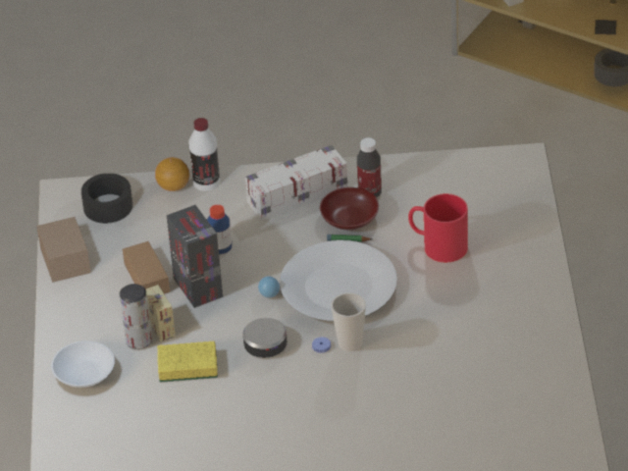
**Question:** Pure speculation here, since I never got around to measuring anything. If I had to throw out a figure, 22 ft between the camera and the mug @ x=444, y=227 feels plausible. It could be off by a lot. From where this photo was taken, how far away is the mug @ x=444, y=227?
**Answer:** Roughly 16.3 ft.

